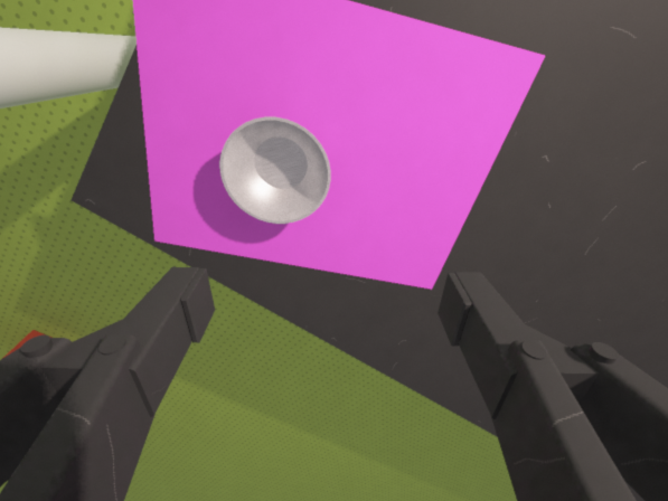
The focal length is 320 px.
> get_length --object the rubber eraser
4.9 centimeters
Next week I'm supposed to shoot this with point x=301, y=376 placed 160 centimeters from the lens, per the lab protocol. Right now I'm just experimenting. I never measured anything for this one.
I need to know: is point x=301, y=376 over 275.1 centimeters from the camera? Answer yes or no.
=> No
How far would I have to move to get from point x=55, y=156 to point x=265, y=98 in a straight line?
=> About 128.5 centimeters
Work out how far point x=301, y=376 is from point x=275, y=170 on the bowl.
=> About 171.6 centimeters
